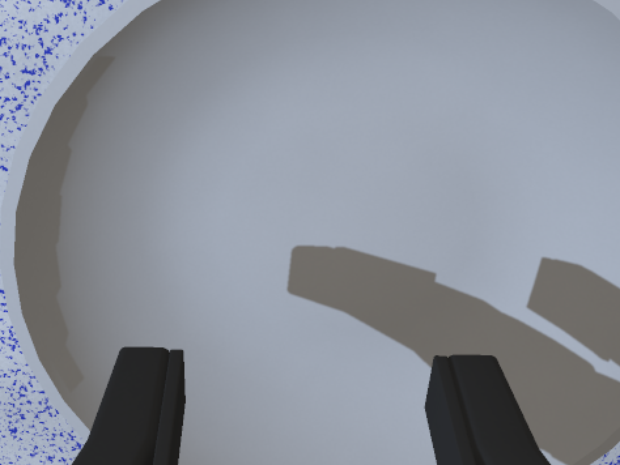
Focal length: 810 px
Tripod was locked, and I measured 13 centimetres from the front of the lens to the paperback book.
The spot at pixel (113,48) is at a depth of 15 centimetres.
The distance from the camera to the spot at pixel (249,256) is 20 centimetres.
